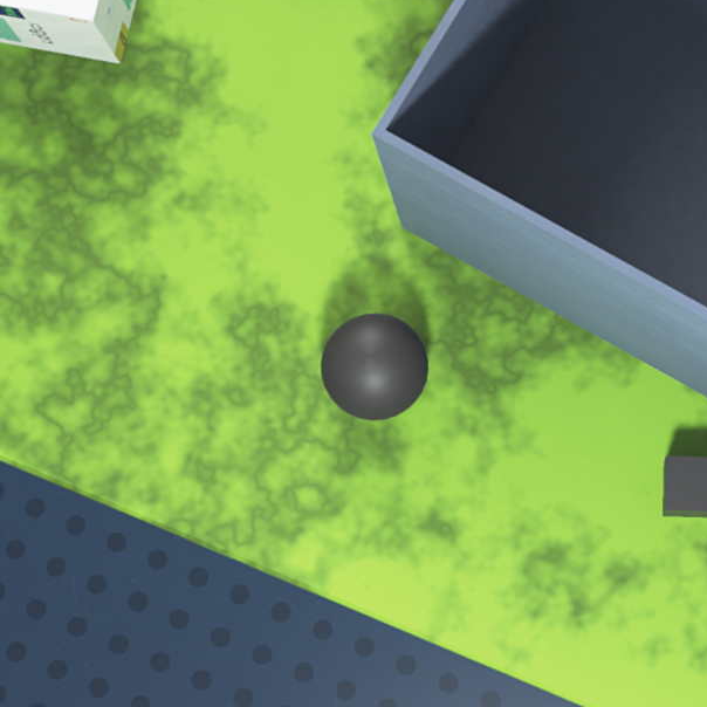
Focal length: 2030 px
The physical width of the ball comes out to 5.5 centimetres.
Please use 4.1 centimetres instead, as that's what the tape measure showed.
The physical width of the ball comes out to 4.1 centimetres.
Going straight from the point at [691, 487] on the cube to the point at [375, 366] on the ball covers 13 centimetres.
